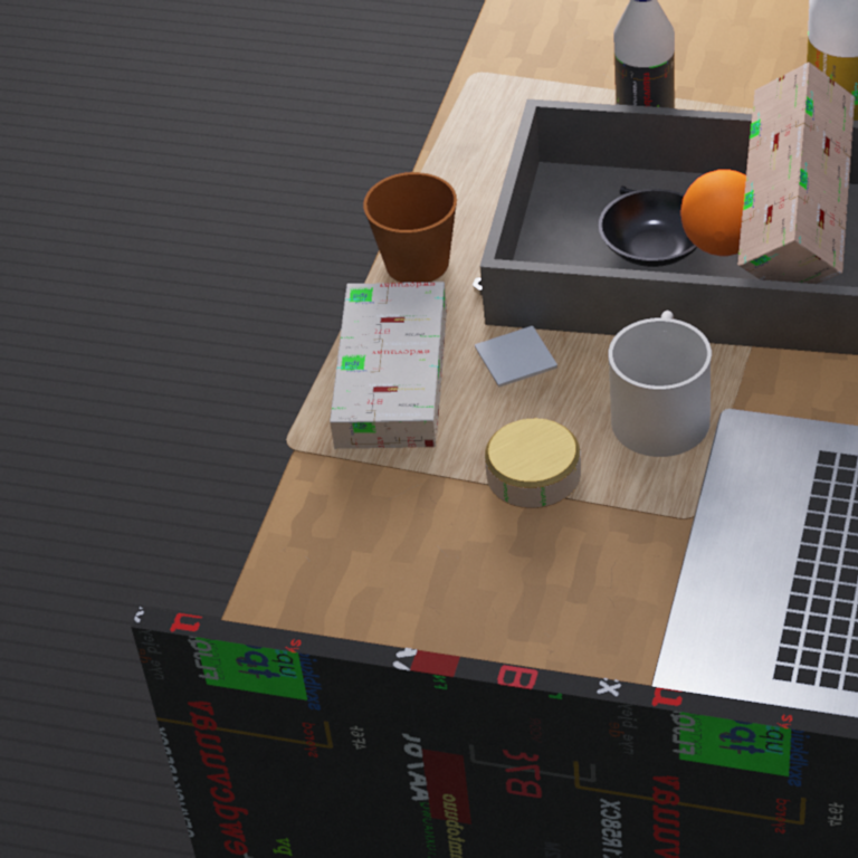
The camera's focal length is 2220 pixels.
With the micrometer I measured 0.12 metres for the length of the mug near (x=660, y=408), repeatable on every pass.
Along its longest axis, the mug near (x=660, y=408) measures 0.12 metres.
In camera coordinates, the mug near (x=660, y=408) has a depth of 1.88 metres.
